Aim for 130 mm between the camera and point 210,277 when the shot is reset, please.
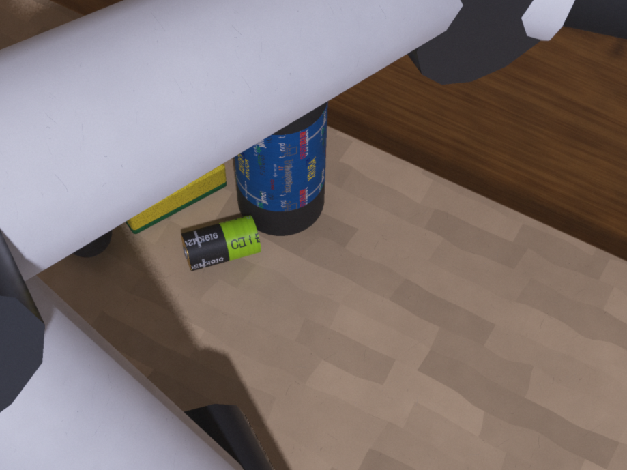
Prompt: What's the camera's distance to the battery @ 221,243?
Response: around 1082 mm

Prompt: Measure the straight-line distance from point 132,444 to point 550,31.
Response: around 348 mm

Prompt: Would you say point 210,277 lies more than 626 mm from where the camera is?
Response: yes

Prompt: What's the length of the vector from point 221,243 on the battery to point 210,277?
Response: around 36 mm

